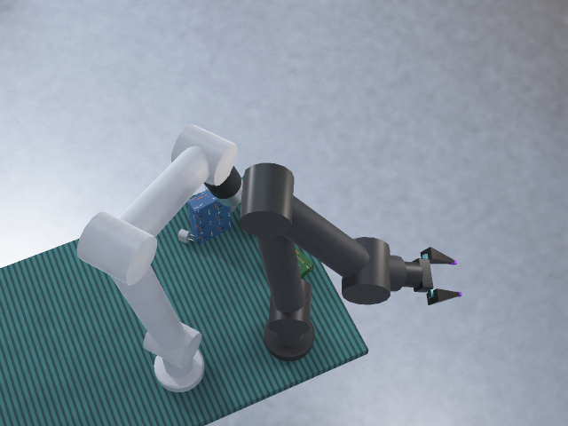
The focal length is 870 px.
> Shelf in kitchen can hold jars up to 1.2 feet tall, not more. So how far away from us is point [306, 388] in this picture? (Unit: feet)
9.5 feet.
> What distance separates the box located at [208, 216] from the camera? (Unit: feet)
Around 7.1 feet.
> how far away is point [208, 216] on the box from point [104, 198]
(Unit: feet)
4 feet
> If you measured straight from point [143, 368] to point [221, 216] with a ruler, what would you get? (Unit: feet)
Roughly 1.4 feet in a straight line.
